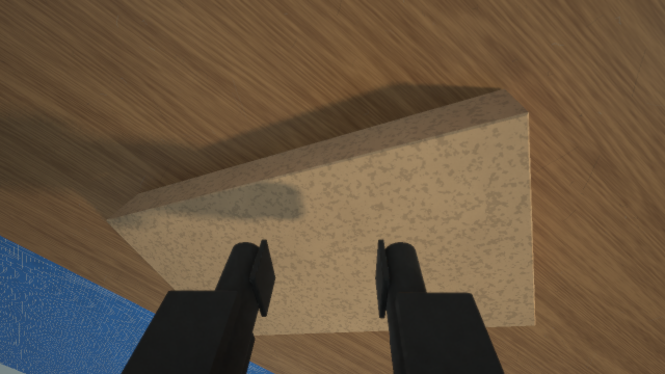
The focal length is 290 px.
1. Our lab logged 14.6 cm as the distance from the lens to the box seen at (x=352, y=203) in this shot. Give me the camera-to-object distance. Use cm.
Relative to the camera, the box seen at (x=352, y=203) sits at a depth of 14.6 cm.
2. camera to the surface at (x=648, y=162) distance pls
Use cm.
The distance from the camera to the surface at (x=648, y=162) is 14 cm.
